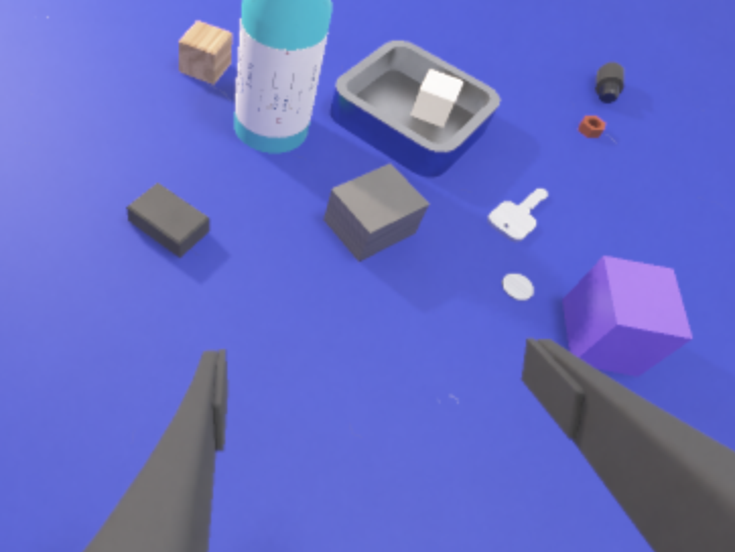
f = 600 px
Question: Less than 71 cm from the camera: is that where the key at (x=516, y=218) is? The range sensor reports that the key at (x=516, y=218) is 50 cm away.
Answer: Yep

